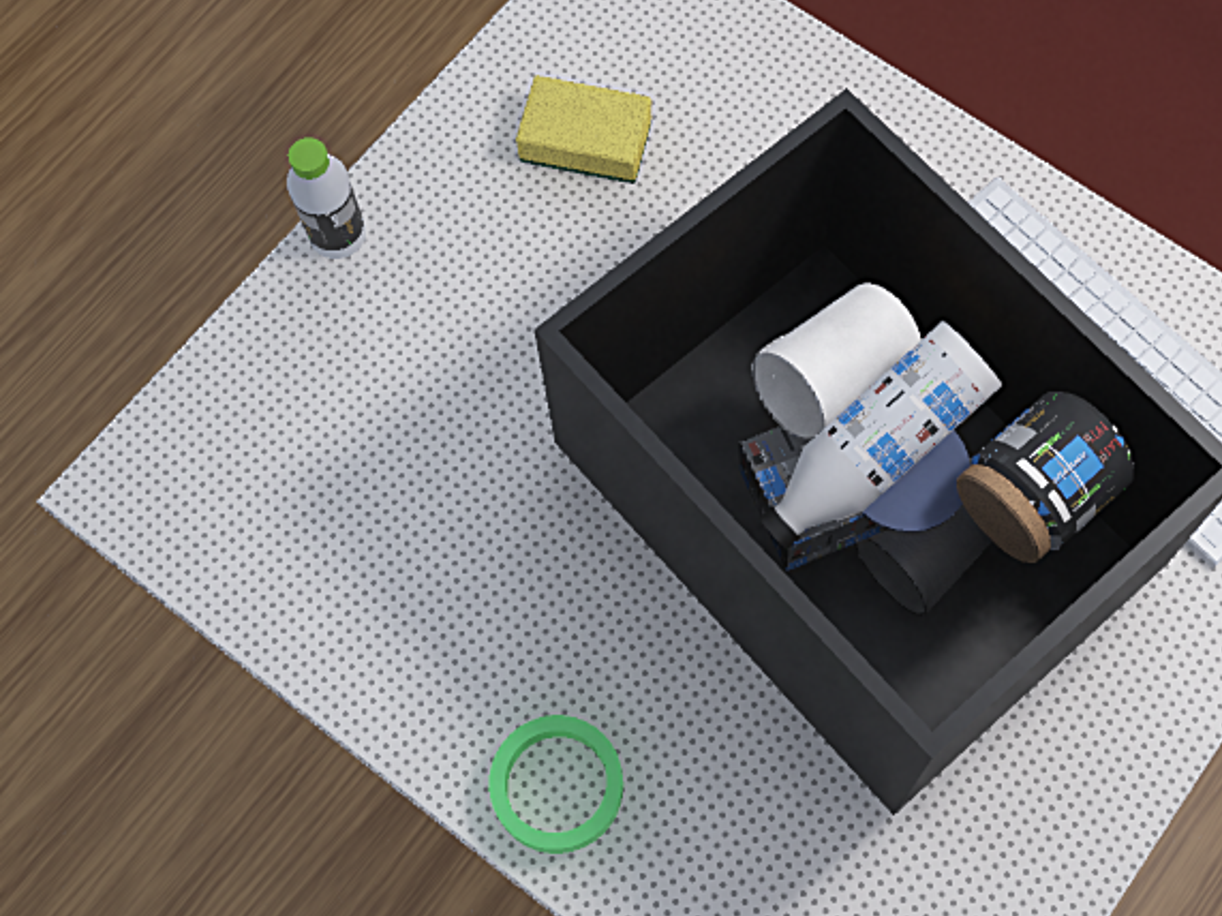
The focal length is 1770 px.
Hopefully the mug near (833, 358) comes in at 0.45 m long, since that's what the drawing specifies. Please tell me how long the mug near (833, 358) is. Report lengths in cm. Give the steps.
Depth ≈ 129.5 cm
Edge pixels: (769, 410), (893, 298)
Size in pixels = √((893 − 769)² + (410 − 298)²) = 167 px
Actual size = depth × size in pixels ÷ focal length = 129.5 × 167 ÷ 1770 = 12.2 cm
